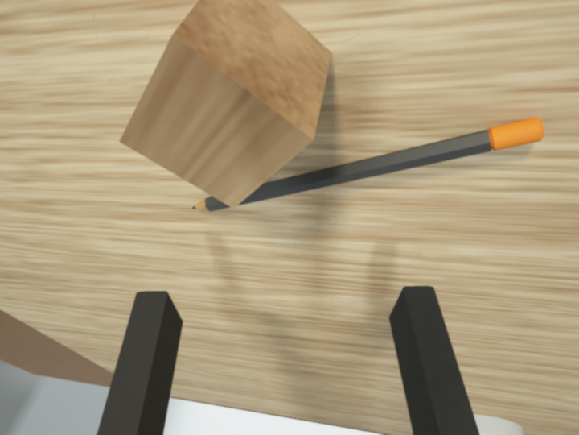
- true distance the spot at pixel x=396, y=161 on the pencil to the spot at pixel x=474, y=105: 1.2 inches
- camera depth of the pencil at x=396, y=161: 5.1 inches
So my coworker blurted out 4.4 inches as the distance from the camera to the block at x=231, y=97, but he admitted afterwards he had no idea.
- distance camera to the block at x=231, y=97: 3.1 inches
